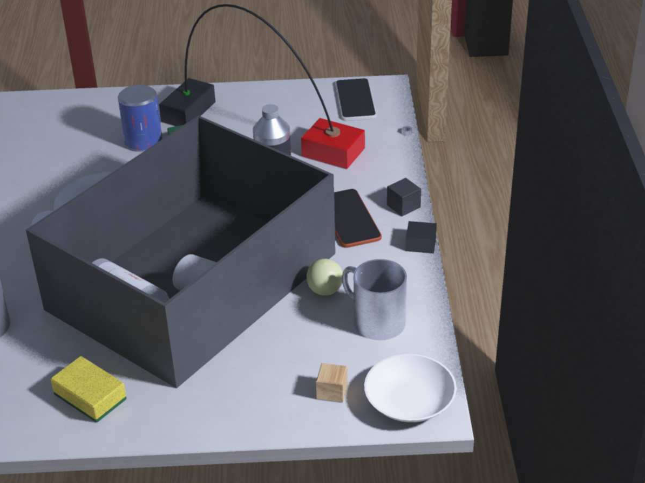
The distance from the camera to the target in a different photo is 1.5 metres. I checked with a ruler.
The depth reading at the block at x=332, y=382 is 1.8 metres.
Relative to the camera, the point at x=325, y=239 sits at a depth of 2.1 metres.
